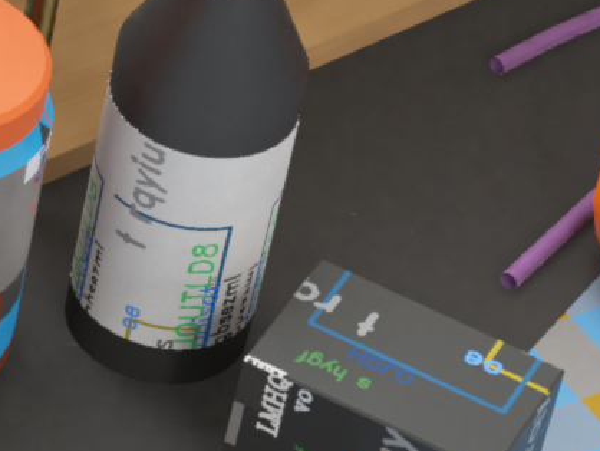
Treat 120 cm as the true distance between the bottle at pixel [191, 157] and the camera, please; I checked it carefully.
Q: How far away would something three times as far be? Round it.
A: 360 cm
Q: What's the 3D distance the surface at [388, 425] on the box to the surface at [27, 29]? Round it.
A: 14 cm
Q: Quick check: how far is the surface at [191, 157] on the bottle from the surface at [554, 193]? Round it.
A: 18 cm
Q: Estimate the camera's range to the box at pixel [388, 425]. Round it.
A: 119 cm
